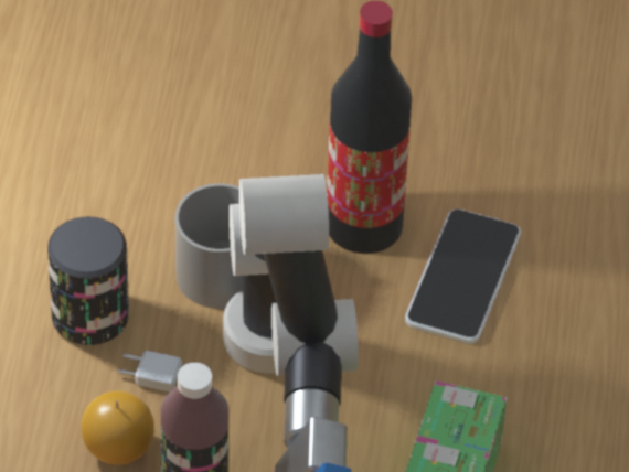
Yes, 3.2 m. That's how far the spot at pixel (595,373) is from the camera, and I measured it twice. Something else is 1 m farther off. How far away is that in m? 4.2 m
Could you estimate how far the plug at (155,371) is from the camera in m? 3.17 m
